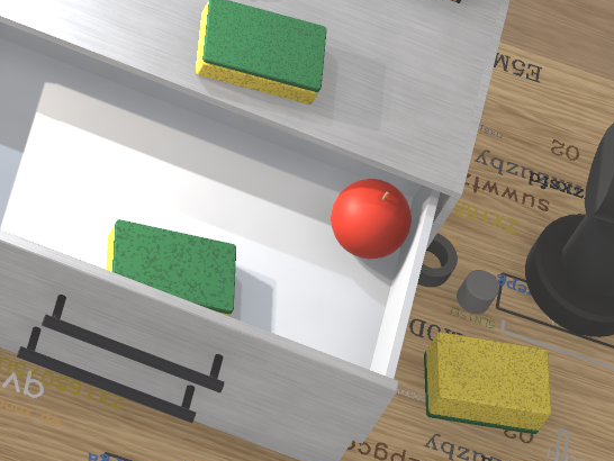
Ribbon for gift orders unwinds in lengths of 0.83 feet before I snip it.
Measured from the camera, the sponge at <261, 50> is 16.8 feet away.
